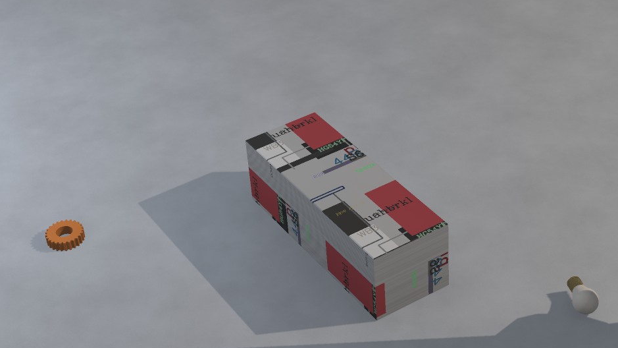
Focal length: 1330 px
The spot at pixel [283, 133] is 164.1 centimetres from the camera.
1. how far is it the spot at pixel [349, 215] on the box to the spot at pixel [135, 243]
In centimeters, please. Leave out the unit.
29.3
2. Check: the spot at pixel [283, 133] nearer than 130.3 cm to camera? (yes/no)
no
